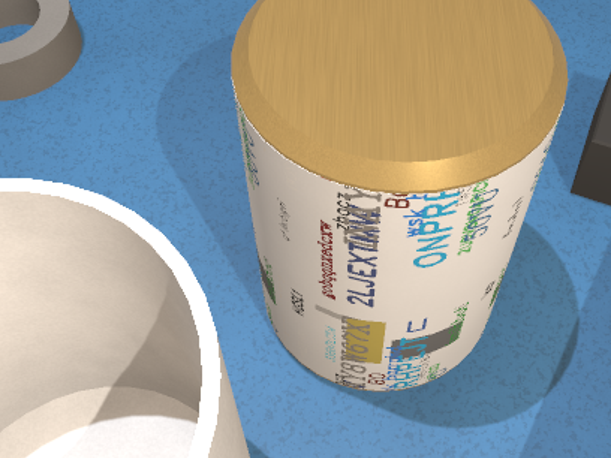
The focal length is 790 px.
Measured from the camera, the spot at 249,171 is 0.185 m away.
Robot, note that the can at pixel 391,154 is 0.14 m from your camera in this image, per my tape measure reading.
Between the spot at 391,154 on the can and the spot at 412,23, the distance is 0.035 m.
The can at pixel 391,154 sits 0.14 m from the camera.
